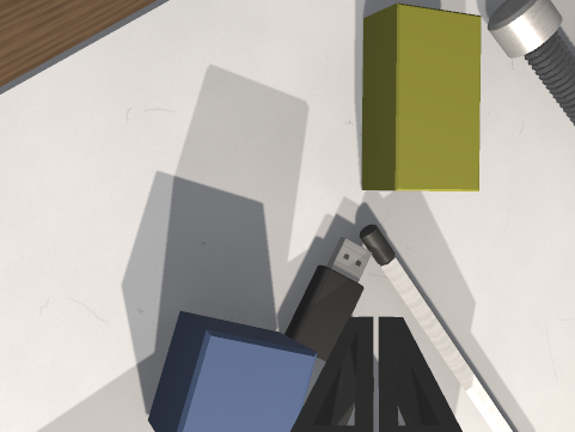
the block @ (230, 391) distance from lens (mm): 198
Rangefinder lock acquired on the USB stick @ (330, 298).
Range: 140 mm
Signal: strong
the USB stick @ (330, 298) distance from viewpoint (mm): 140
